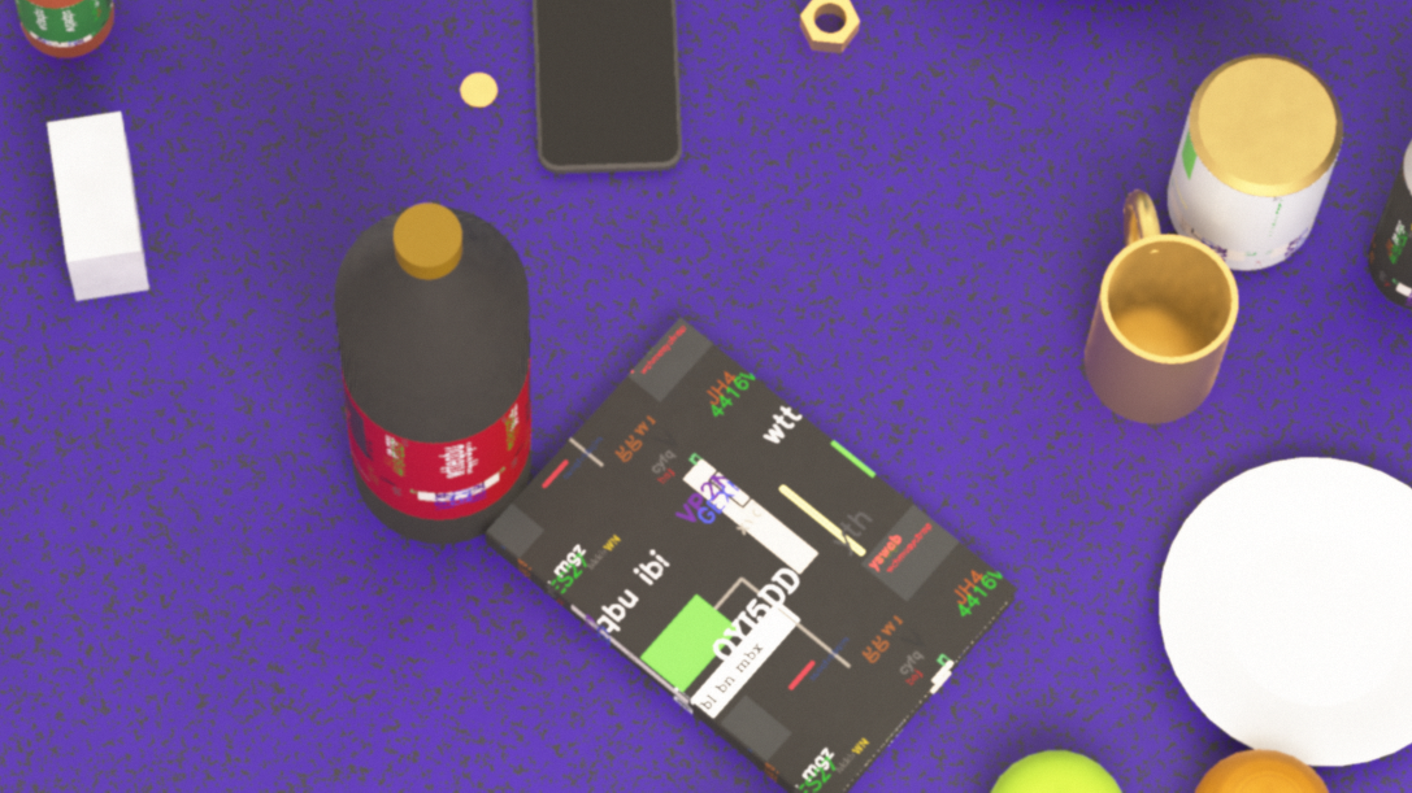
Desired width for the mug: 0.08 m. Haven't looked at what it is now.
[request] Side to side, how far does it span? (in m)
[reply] 0.07
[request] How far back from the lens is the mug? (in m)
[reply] 2.73
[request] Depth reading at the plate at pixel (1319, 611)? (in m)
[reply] 2.68
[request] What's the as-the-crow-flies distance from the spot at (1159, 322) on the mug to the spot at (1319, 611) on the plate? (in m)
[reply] 0.17
